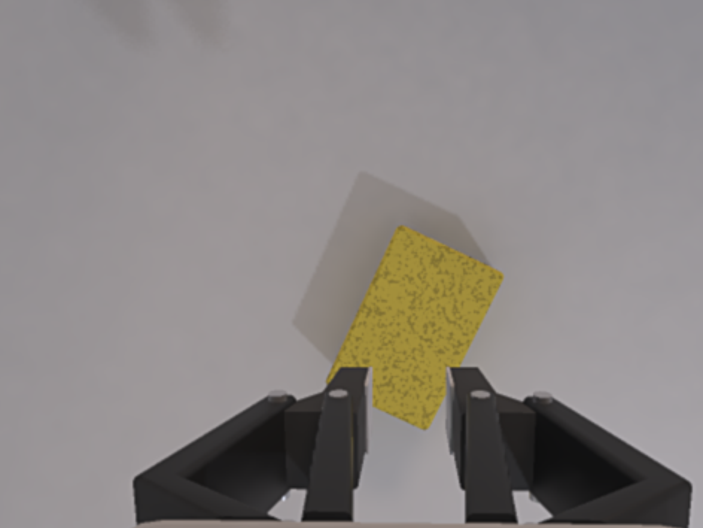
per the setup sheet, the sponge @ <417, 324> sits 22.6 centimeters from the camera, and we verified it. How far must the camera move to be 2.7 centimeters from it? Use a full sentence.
That comes to 19.9 centimeters.
